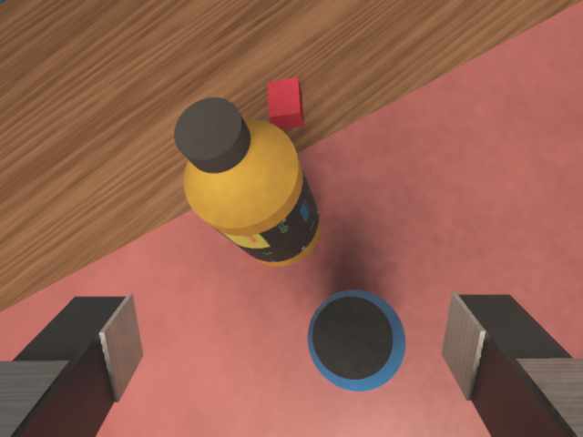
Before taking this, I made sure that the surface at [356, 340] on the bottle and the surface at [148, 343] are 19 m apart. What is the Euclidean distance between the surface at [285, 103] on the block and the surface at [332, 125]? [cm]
4.2 cm
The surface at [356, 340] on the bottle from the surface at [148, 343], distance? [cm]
About 19.3 cm, going by the photo. Is 19 m a typo?
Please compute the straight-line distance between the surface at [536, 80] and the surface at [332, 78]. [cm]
15.4 cm
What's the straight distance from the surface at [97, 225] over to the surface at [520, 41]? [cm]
37.3 cm
